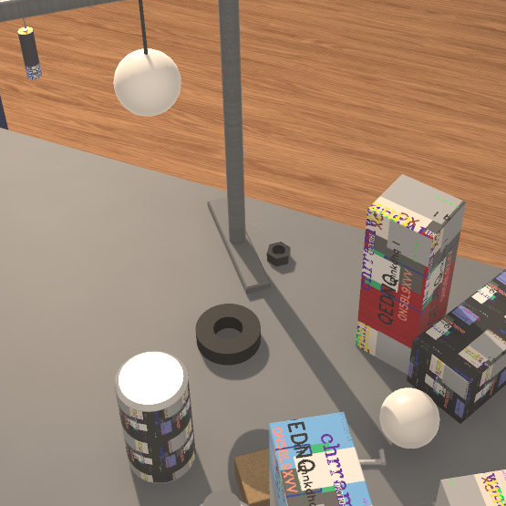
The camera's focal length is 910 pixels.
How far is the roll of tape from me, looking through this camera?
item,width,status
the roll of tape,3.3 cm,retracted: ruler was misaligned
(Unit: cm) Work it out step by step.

Physical size ≈ 6.9 cm
Edges: (196, 334), (260, 334)
Size in the image = 260 − 196 = 64 px
Depth = focal length × physical size ÷ size in the image = 910 × 6.9 ÷ 64 = 98.1 cm
